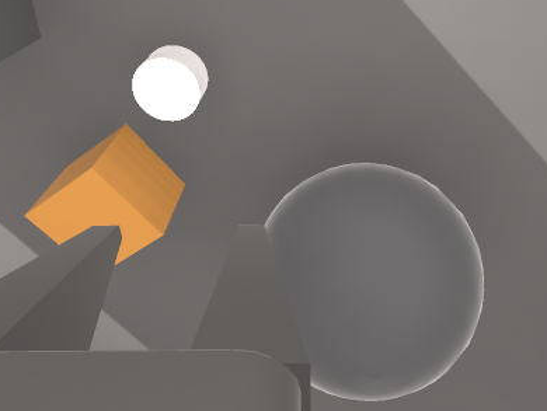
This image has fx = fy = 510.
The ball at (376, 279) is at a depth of 11.7 cm.
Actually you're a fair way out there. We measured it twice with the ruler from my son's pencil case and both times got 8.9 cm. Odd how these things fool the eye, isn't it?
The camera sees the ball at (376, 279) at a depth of 8.9 cm.
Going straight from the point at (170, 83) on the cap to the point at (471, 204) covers 8.2 cm.
